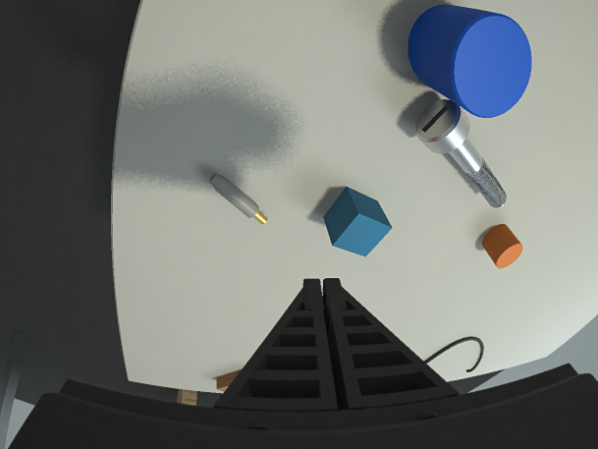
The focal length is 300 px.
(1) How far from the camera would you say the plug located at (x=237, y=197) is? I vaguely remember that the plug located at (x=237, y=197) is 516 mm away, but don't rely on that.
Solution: roughly 172 mm
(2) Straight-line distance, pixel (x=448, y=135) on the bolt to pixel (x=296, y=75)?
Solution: roughly 83 mm
